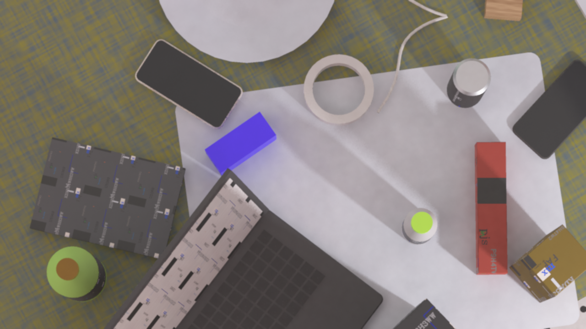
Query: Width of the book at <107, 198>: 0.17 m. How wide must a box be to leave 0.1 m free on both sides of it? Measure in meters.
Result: It works out to 0.37 m.
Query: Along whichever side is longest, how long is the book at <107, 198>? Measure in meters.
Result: 0.25 m.
